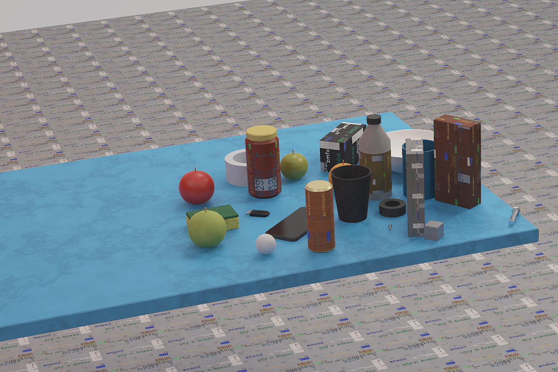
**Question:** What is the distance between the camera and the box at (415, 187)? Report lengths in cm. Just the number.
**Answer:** 281

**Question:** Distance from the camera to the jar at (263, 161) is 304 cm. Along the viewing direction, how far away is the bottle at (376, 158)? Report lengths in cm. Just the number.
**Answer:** 300

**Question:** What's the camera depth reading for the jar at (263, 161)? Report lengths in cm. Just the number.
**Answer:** 304

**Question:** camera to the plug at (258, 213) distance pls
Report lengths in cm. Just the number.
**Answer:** 298

